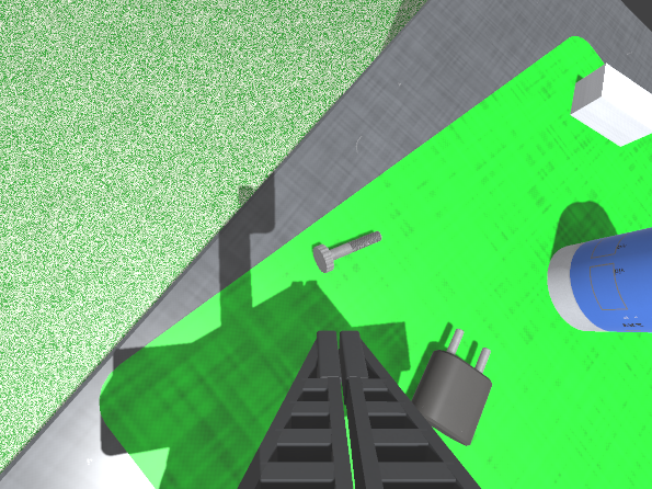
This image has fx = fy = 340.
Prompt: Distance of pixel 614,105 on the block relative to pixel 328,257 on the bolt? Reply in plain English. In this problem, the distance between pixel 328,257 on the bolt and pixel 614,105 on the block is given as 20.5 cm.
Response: According to the information above, 20.5 cm.

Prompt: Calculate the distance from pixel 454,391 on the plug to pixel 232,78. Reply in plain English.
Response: Straight line: 94.7 cm.

